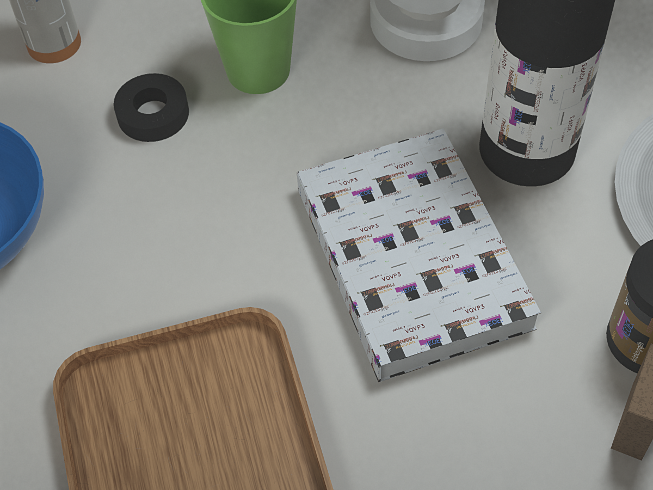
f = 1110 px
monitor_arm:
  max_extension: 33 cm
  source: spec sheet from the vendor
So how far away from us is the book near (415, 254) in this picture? Roughly 92.4 cm.
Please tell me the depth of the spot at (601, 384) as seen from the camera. Looks like 88.4 cm.
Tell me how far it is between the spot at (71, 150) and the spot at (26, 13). Straight line: 13.5 cm.
